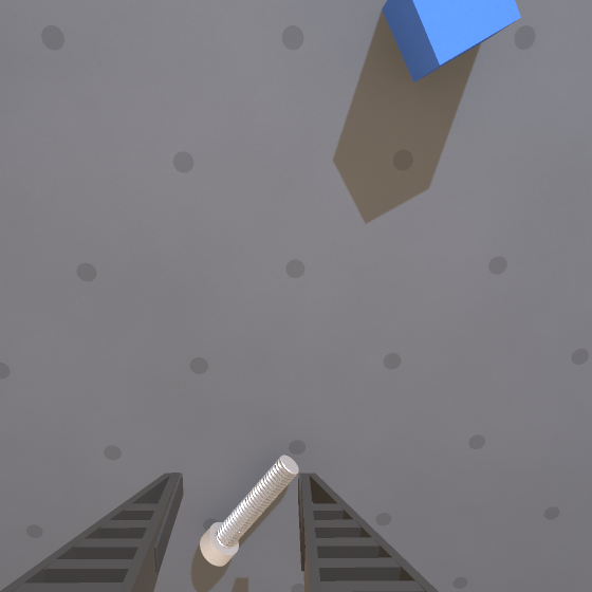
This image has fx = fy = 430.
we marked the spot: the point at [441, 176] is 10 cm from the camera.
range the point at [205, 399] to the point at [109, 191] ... 5.6 cm.
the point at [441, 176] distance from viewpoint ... 10 cm.
